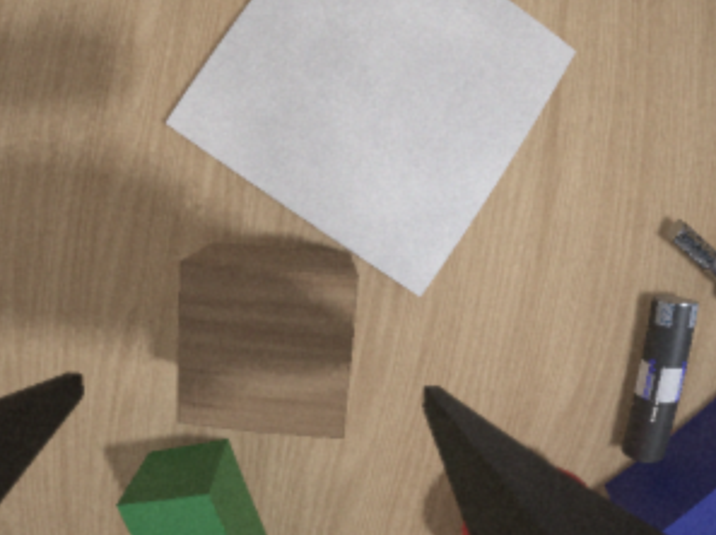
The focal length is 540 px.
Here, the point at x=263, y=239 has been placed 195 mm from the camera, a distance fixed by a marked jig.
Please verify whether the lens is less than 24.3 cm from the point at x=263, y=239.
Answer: yep
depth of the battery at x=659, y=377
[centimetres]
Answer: about 19.7 cm
